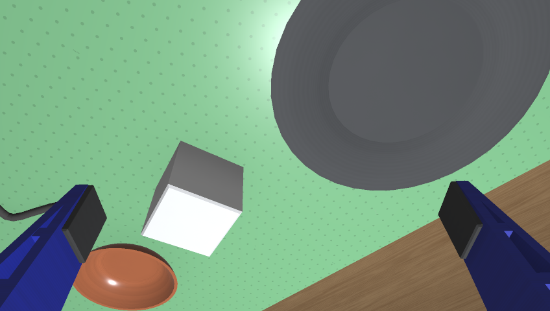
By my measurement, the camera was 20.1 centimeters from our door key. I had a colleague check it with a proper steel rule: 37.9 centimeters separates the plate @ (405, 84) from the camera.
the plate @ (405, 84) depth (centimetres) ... 37.9
